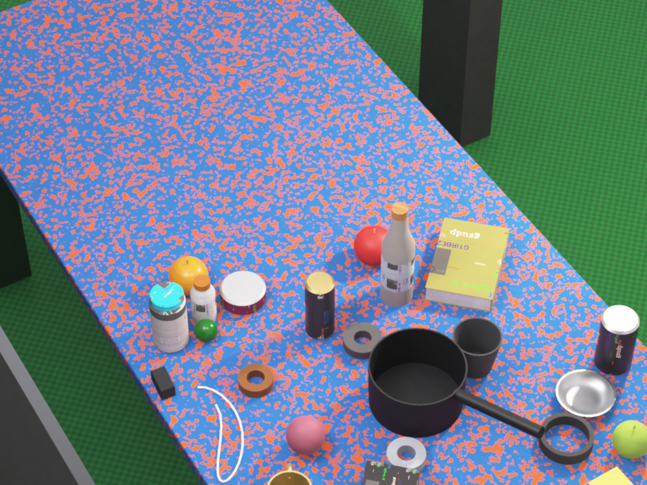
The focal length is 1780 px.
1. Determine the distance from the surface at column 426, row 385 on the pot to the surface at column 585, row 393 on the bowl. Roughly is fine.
About 0.3 metres, straight-line.
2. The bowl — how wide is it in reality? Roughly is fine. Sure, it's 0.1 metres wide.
Using the given value, 0.1 metres.
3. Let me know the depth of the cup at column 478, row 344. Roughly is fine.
The depth is 3.1 metres.
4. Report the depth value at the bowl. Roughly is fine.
That's 3.1 metres.
